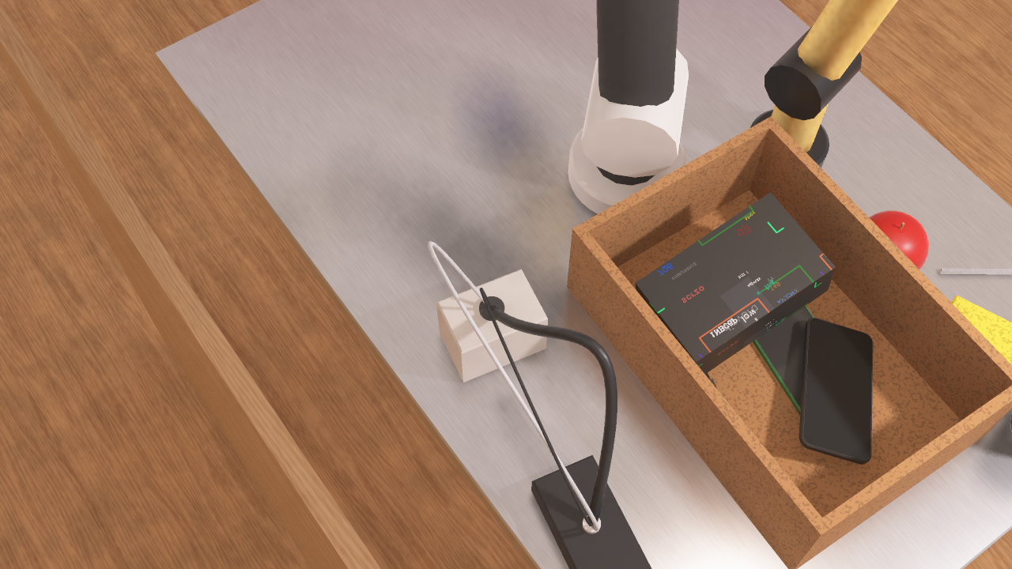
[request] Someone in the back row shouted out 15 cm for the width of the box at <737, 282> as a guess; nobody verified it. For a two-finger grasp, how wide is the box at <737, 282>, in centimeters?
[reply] 11.5 cm
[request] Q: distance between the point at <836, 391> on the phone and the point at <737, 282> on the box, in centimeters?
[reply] 15.7 cm
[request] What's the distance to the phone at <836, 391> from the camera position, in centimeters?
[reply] 117.4 cm
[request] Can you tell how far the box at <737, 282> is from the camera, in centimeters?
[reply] 114.7 cm
